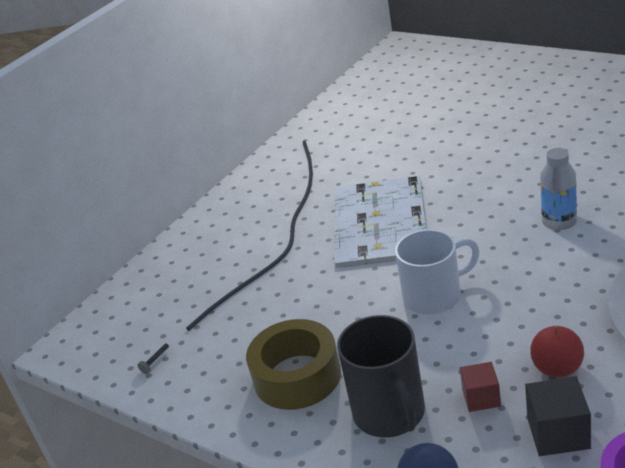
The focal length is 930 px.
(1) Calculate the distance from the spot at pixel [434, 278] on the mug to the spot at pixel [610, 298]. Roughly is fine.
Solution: As the crow flies, the spot at pixel [434, 278] on the mug to the spot at pixel [610, 298] is 22 centimetres.
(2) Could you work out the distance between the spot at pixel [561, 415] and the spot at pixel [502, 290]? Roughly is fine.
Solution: The Euclidean distance from the spot at pixel [561, 415] to the spot at pixel [502, 290] measures 29 centimetres.
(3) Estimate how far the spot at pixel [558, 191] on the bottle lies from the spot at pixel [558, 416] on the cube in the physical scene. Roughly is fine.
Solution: The vector from the spot at pixel [558, 416] on the cube to the spot at pixel [558, 191] on the bottle has a length of 41 centimetres.
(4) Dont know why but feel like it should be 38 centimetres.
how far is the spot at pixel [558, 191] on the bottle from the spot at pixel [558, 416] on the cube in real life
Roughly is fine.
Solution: A straight line from the spot at pixel [558, 416] on the cube to the spot at pixel [558, 191] on the bottle would be 41 centimetres long.
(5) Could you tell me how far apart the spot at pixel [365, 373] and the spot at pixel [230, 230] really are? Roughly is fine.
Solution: The vector from the spot at pixel [365, 373] to the spot at pixel [230, 230] has a length of 52 centimetres.
